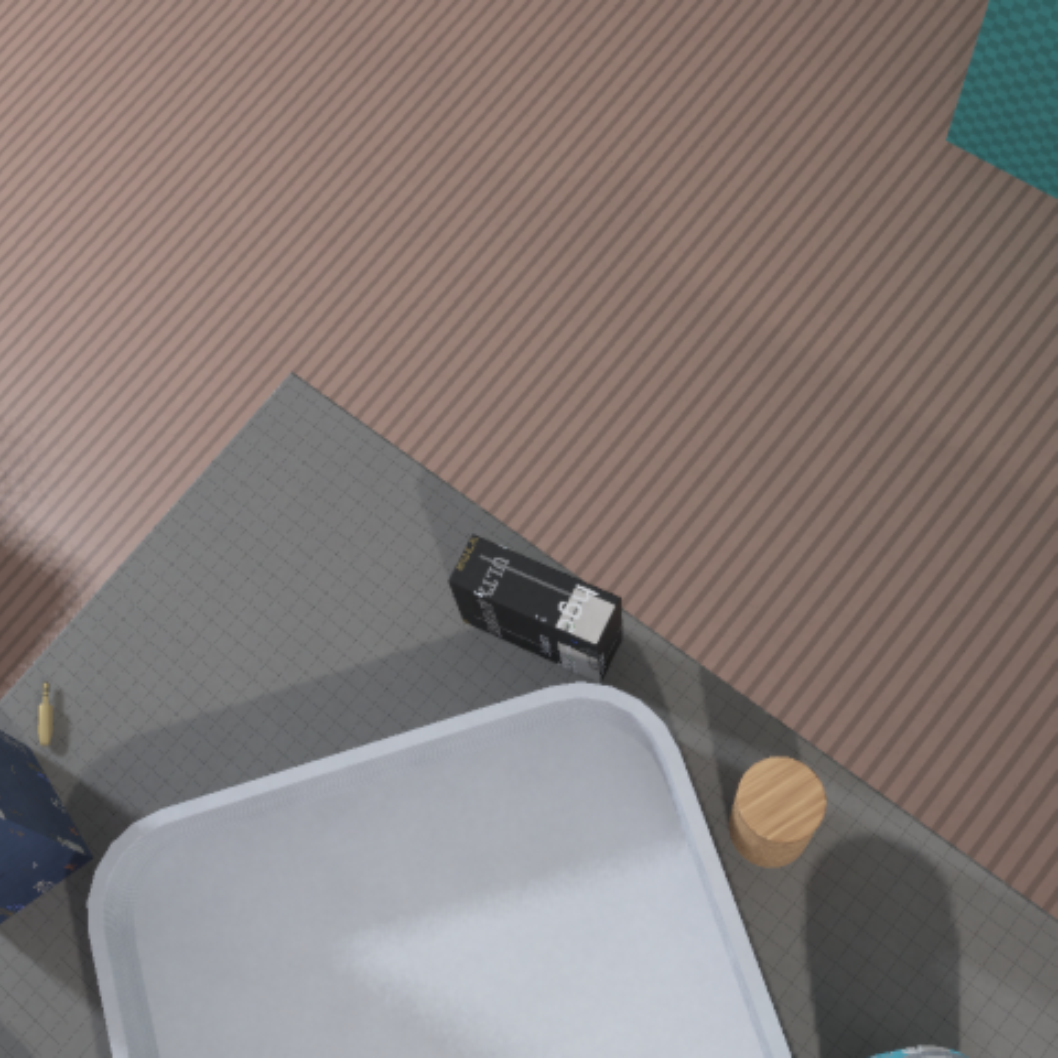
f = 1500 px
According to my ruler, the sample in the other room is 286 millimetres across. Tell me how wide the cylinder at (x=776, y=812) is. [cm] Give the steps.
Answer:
Depth ≈ 70.4 cm
Endpoints: (737, 792), (814, 831)
Size in pixels = √((814 - 737)² + (831 - 792)²) = 86 px
Actual size = depth × size in pixels / focal length = 70.4 × 86 / 1500 = 4.0 cm
